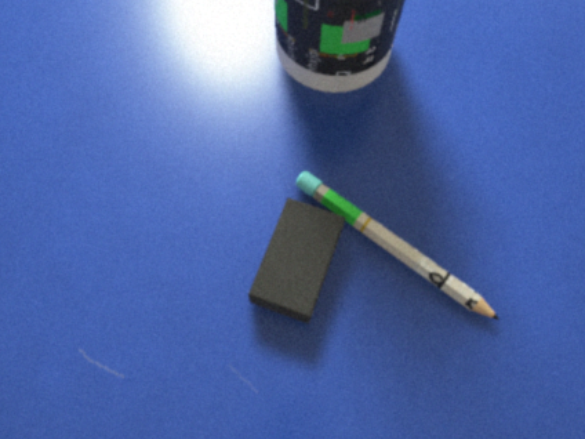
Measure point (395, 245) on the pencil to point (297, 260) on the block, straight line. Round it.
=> Estimated: 0.05 metres.
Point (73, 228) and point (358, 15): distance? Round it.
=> I'd say 0.17 metres.
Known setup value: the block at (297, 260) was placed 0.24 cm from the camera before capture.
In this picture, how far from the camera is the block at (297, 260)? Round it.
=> About 0.24 metres, going by the photo. Is 0.24 cm a typo?
